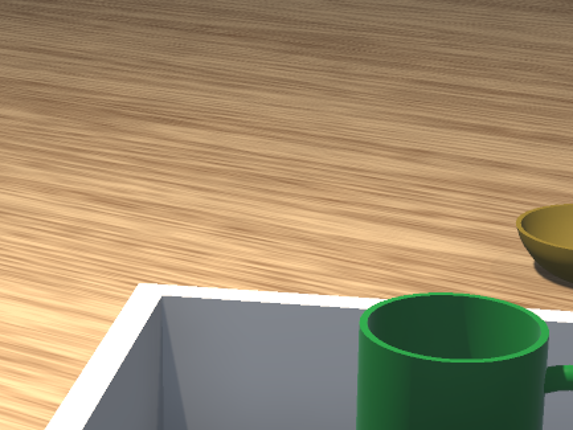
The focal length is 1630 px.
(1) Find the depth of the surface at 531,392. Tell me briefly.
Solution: Its depth is about 0.609 meters.
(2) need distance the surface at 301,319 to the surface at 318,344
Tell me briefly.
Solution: 0.014 meters
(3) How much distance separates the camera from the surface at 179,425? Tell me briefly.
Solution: 0.74 meters, roughly.
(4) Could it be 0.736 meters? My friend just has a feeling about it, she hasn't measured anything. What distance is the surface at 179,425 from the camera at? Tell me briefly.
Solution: 0.74 meters.
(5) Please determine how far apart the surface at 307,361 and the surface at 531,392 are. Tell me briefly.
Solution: I get 0.138 meters.
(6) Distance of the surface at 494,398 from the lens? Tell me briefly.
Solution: Around 0.599 meters.
